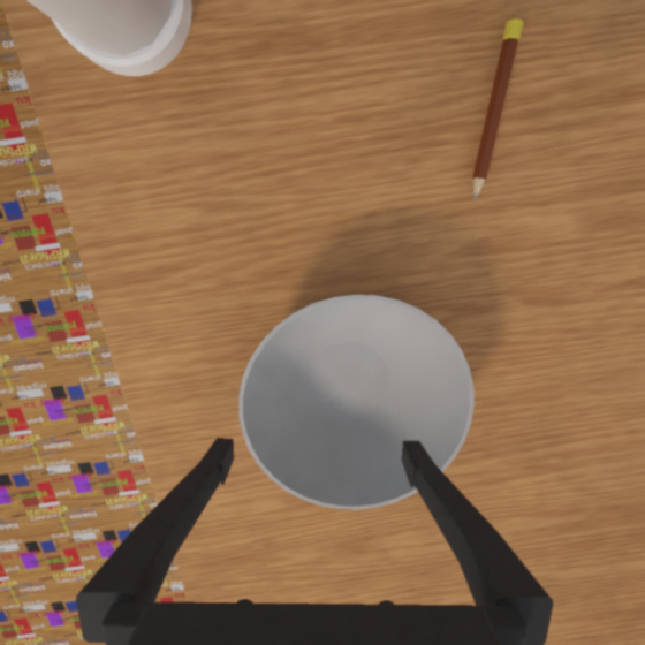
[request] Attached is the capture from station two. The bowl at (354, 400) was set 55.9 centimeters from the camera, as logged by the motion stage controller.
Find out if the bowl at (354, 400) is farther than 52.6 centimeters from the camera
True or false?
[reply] True.
